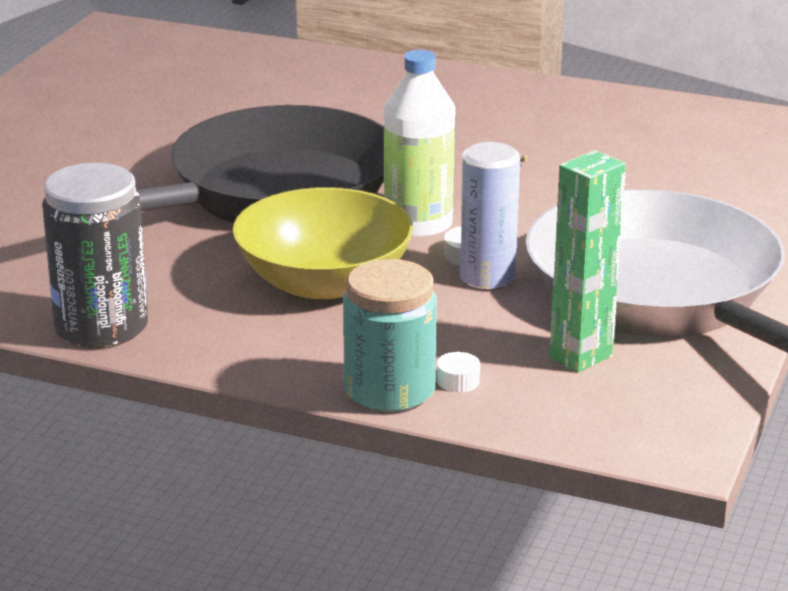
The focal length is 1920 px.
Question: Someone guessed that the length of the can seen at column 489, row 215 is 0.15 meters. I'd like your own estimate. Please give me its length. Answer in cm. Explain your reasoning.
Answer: Depth ≈ 180.5 cm
Endpoints: (487, 289), (491, 142)
Apparent size = √((491 - 487)² + (289 - 142)²) = 147 px
Real size = depth · apparent size / focal length = 180.5 · 147 / 1920 = 13.8 cm
